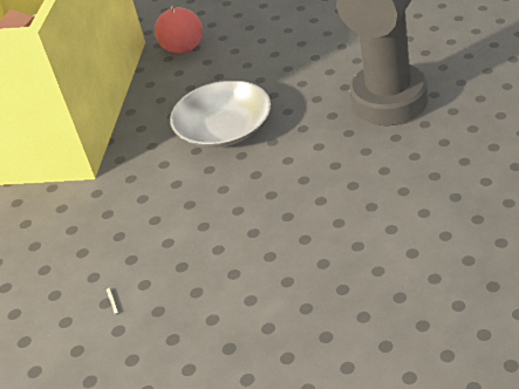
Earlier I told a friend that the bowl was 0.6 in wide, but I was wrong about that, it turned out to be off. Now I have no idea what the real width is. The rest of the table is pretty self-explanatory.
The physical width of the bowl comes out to 5 in.
